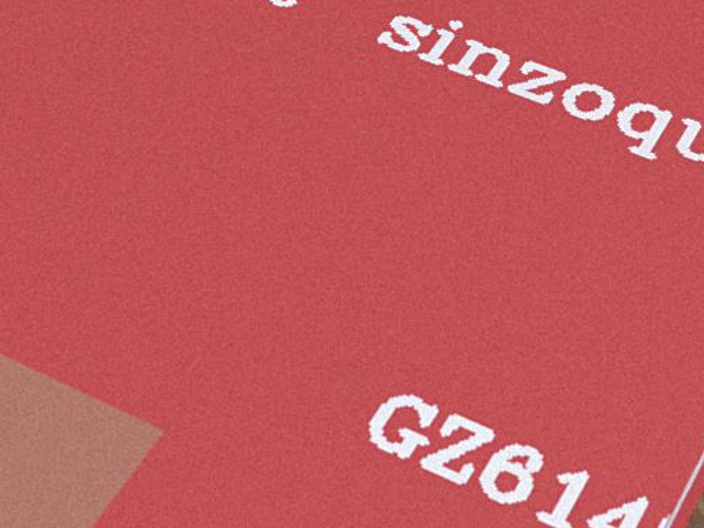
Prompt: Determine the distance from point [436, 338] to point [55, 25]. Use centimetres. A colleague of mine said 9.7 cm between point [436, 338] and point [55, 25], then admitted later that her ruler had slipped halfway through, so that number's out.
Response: 7.4

